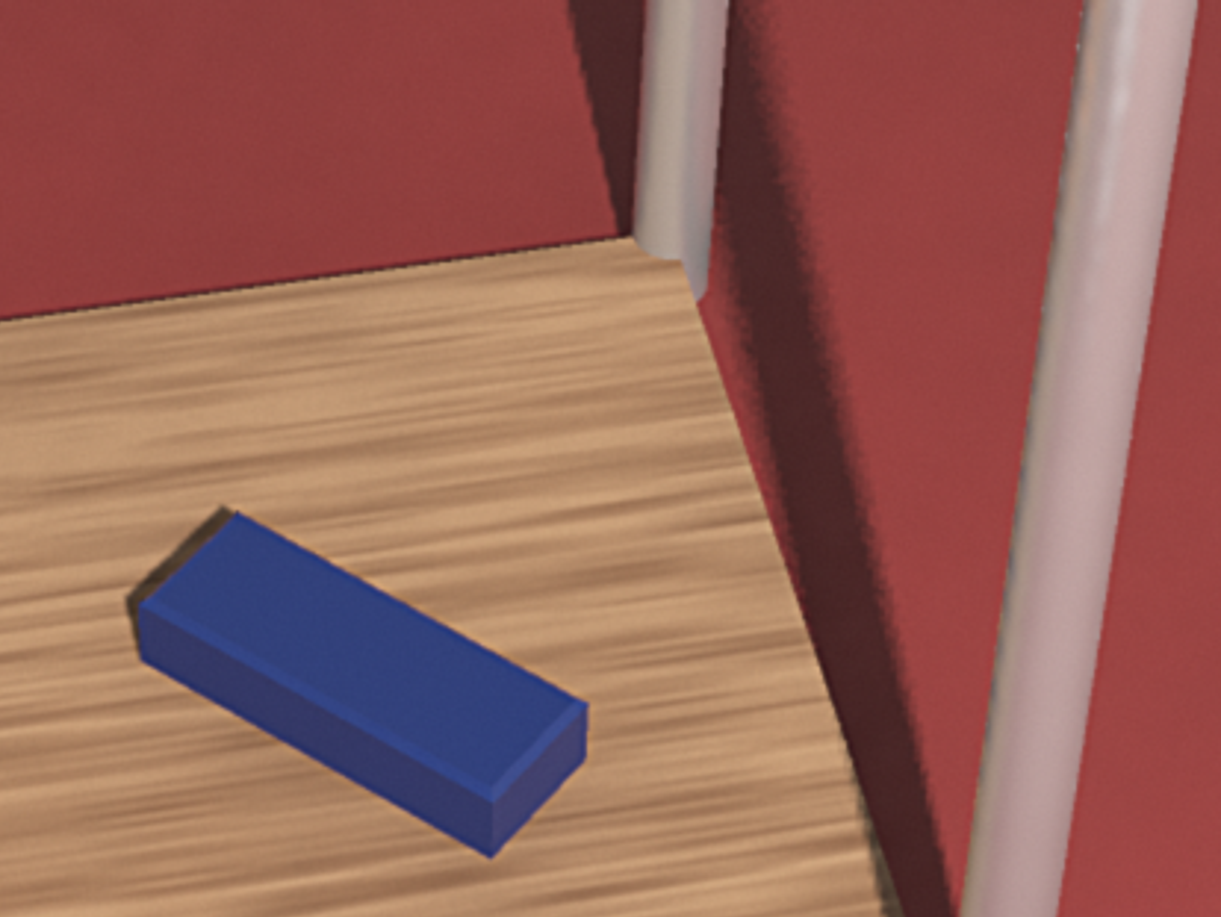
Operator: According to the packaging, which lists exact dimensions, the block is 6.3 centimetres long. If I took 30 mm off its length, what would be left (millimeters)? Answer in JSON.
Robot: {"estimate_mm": 33}
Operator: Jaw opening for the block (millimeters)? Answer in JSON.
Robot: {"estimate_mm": 25}
